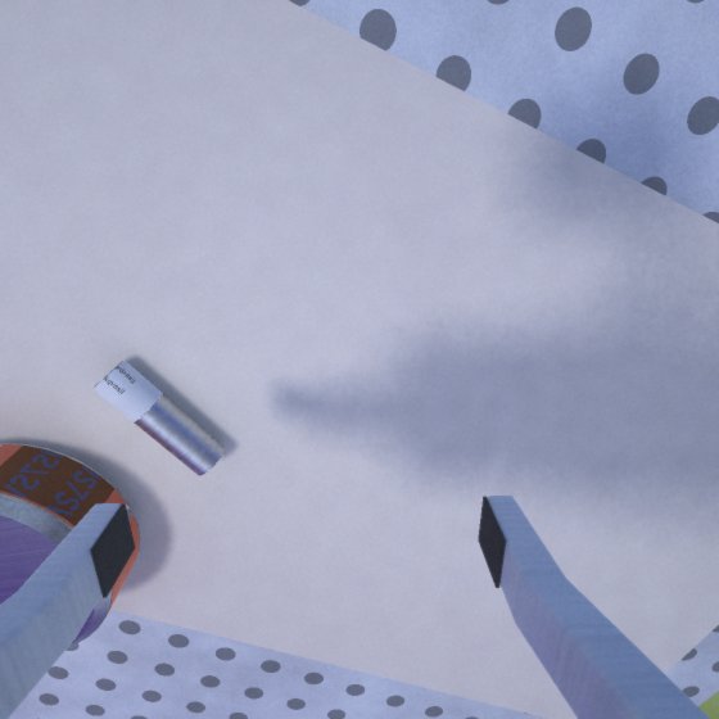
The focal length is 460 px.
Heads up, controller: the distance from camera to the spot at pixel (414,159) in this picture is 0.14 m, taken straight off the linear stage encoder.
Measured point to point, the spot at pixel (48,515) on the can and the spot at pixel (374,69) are 0.175 m apart.
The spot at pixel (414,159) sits 0.14 m from the camera.
